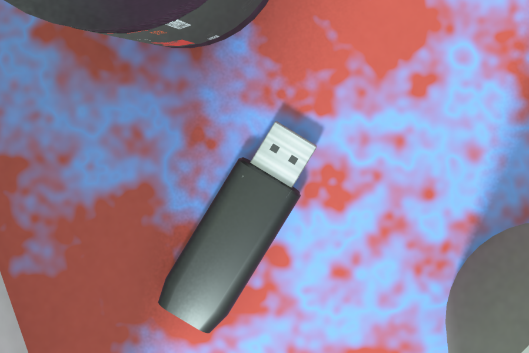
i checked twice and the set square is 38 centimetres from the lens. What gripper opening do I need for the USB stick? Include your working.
Depth ≈ 24.1 cm
Edge pixels: (209, 208), (270, 245)
Span in pixels = sqrt((270 - 209)^2 + (245 - 208)^2) = 71 px
Focal length ≈ 990 px
Actual span = depth * span in pixels / focal length = 24.1 * 71 / 990 = 1.7 cm
